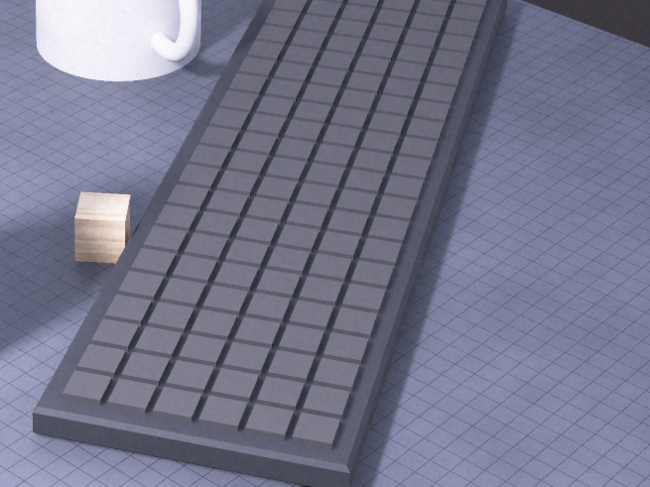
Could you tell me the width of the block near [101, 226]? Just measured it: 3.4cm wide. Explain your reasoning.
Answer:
Real span ≈ 3.4 cm (your figure)
So the width is 3.4 cm.
